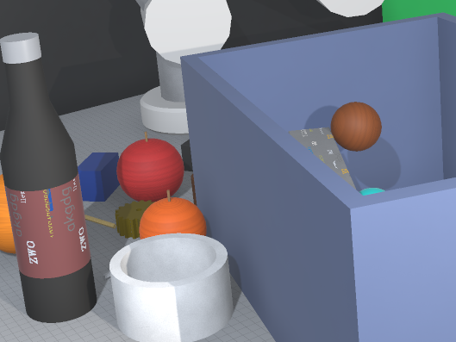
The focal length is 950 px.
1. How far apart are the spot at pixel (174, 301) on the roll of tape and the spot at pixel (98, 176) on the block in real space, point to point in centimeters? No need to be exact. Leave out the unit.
30
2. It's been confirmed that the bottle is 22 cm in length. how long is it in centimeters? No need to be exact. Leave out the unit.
22
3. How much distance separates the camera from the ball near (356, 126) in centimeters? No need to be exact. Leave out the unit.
74
